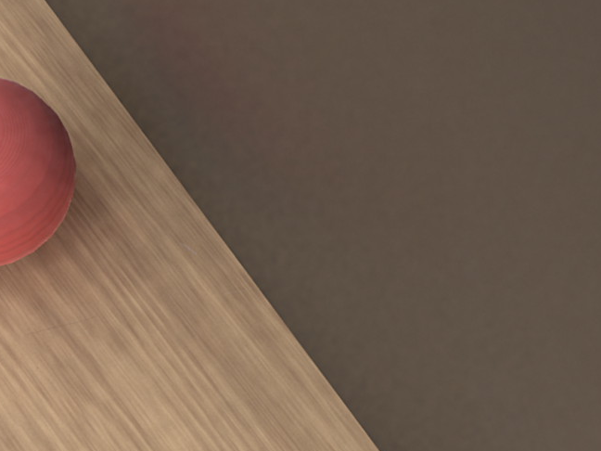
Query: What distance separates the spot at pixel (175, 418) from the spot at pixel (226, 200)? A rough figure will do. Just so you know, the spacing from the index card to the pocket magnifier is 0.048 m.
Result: about 0.09 m
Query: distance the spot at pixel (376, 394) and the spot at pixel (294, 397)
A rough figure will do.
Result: about 0.07 m
